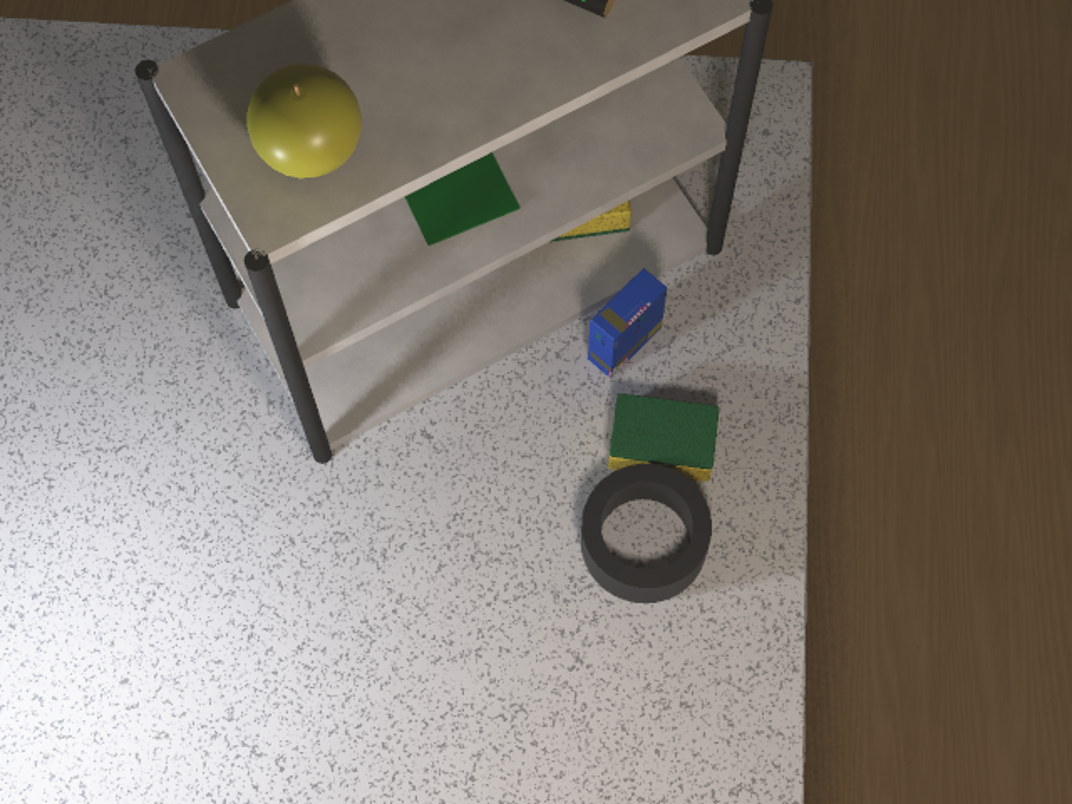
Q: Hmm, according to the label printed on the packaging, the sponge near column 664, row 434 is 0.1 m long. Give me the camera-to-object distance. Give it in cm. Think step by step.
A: Real size ~ 10.0 cm, as given
Endpoints: (614, 431), (713, 443)
Size in pixels = sqrt((713 - 614)**2 + (443 - 431)**2) = 100 px
Focal length ~ 1800 px
Distance = focal length * real size / size in pixels = 1800 * 10.0 / 100 = 180.0 cm
